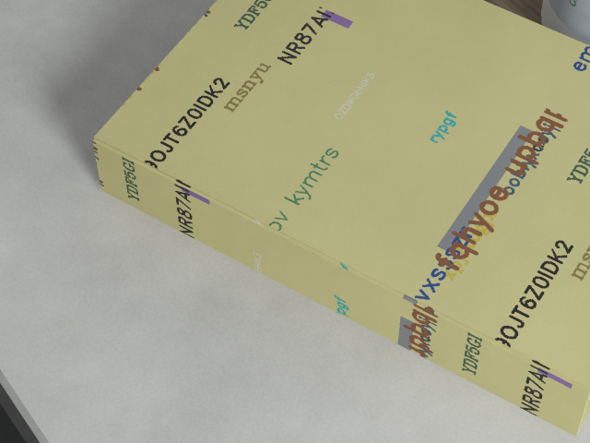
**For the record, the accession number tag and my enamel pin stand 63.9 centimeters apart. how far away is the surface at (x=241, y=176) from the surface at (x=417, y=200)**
5.5 centimeters

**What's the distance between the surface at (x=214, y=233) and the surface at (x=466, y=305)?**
8.8 centimeters

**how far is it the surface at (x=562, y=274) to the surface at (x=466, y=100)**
7.3 centimeters

